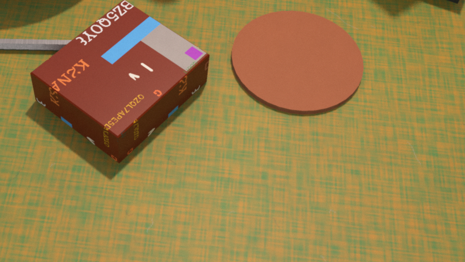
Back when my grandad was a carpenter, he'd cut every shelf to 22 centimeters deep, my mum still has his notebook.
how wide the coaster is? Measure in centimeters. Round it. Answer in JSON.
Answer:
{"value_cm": 9}
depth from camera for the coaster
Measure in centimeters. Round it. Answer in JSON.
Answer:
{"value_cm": 50}
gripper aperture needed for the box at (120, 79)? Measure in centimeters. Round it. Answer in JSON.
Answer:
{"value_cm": 9}
